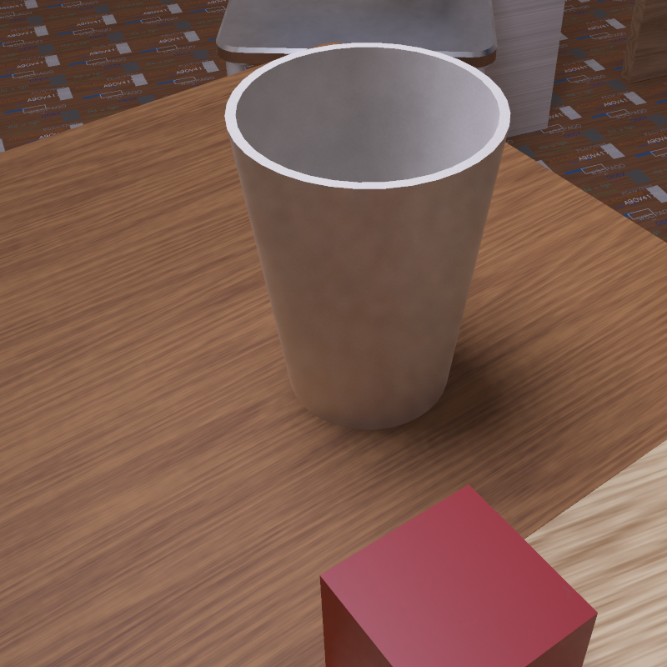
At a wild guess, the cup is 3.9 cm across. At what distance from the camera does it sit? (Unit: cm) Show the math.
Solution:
True span ≈ 7.0 cm
Edge pixels: (260, 260), (489, 203)
Apparent span = sqrt((489 - 260)^2 + (260 - 203)^2) = 236 px
Focal length ≈ 970 px
Distance from the camera = focal length * true span / apparent span = 970 * 7.0 / 236 = 28.8 cm
